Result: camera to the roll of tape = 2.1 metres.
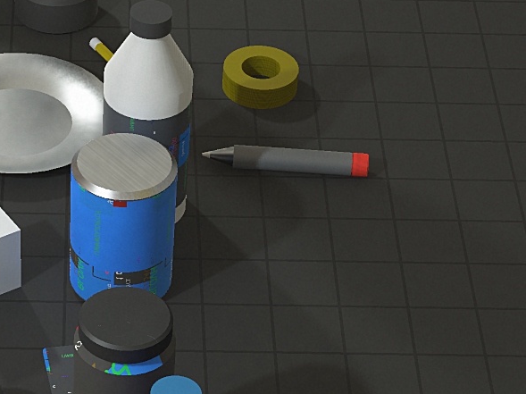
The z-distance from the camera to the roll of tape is 2.1 metres.
